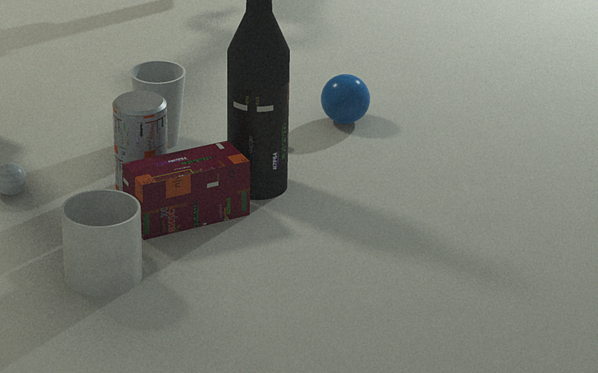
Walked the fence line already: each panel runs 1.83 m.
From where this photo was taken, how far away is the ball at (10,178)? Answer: 2.21 m
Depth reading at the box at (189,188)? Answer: 2.15 m
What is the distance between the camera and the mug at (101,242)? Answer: 2 m
